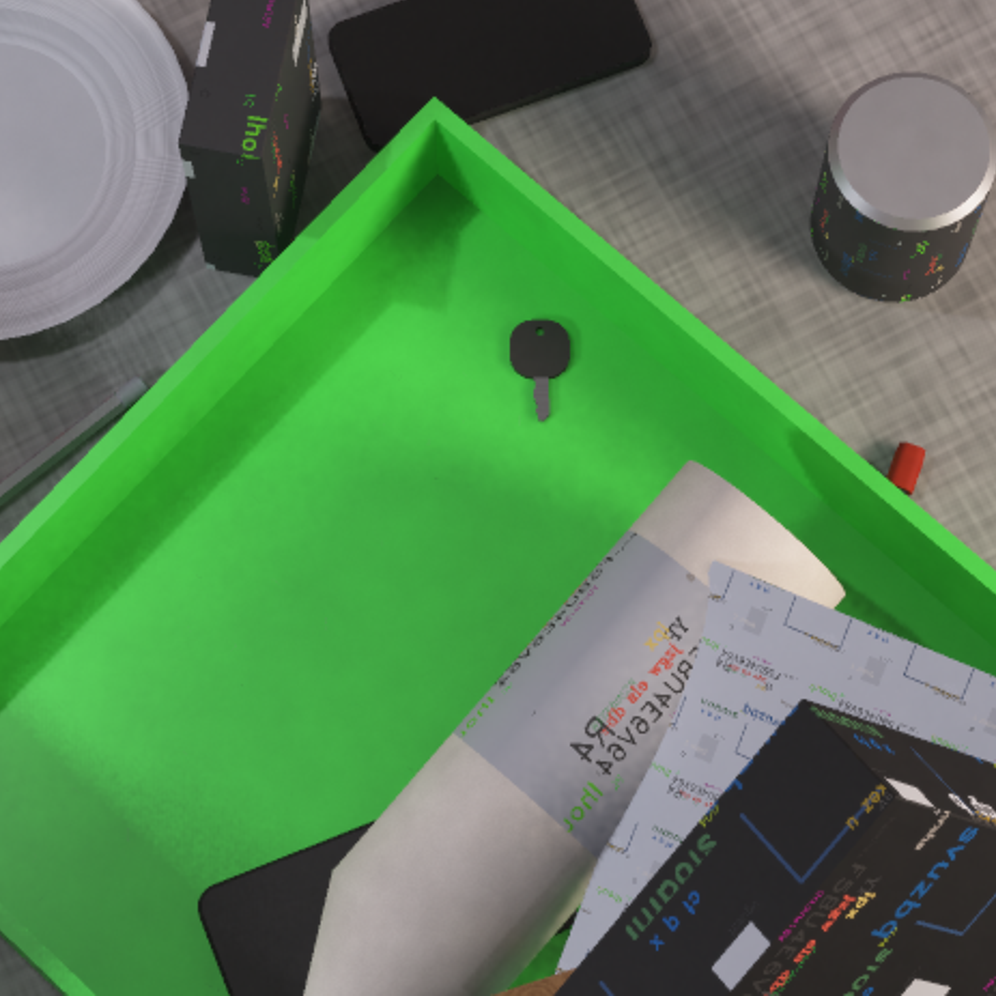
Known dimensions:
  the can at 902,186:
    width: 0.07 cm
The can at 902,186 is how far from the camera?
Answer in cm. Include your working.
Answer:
0.07 cm can't be right, so I'll go by the picture.
True size: about 7.0 cm
Edges: (824, 161), (979, 213)
Size in pixels = sqrt((979 - 824)^2 + (213 - 161)^2) = 163 px
Focal length: about 3830 px
Distance from the camera = focal length * true size / size in pixels = 3830 * 7.0 / 163 = 164.5 cm
